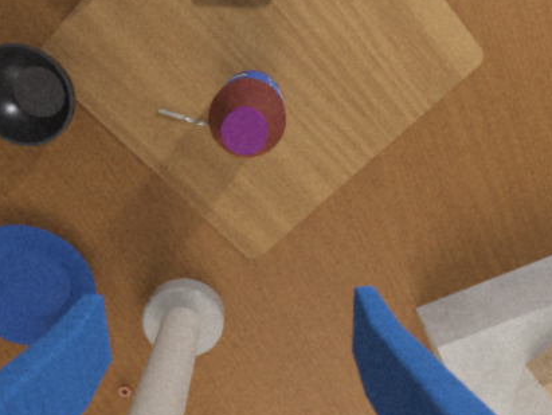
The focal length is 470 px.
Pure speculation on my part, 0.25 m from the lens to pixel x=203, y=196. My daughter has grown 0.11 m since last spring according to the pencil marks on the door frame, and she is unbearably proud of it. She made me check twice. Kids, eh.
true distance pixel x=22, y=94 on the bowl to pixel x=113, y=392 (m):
0.36
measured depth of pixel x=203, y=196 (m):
0.49
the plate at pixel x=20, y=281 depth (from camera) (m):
0.52
